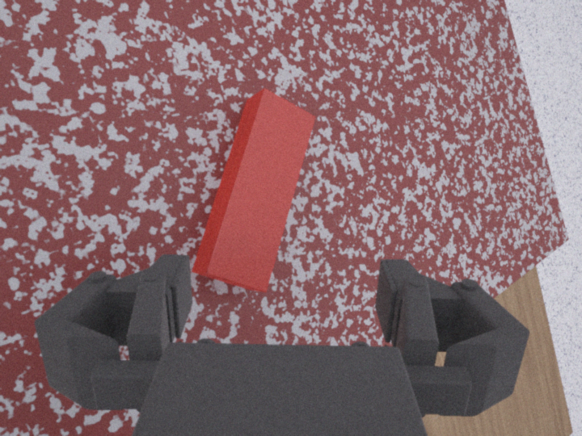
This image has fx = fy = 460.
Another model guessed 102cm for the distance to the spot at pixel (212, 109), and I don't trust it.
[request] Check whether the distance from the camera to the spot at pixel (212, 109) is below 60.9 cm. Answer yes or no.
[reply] Yes
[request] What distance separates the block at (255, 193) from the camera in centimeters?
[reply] 17.7 cm
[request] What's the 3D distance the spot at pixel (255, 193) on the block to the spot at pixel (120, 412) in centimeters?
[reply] 9.2 cm
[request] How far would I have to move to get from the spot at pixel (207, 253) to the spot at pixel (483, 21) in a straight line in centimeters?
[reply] 23.2 cm
